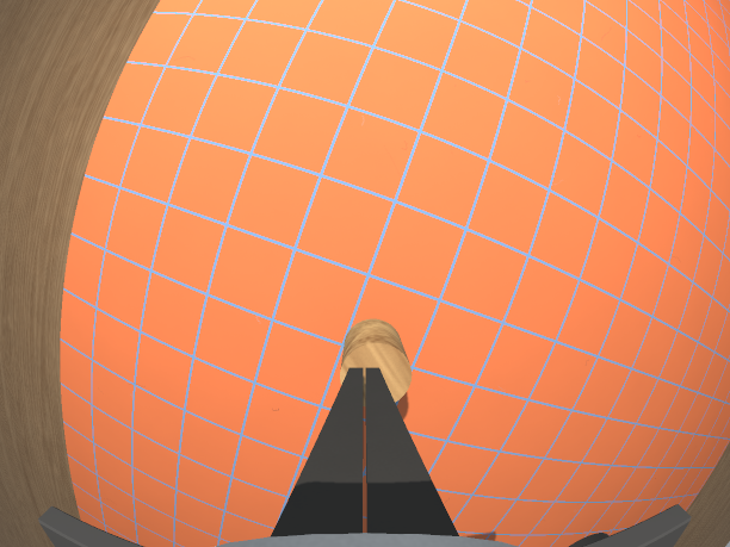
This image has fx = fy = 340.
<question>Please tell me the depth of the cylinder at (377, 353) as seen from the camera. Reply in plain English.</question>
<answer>The depth is 14.9 centimetres.</answer>
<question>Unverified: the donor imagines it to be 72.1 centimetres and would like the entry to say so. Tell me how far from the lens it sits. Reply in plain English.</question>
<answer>Looks like 14.9 centimetres.</answer>
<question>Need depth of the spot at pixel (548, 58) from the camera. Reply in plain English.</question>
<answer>About 17.3 centimetres.</answer>
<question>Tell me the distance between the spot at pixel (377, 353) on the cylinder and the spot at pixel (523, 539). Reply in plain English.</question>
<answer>approx 25.5 centimetres</answer>
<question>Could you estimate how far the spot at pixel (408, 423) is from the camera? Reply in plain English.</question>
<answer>Around 20 centimetres.</answer>
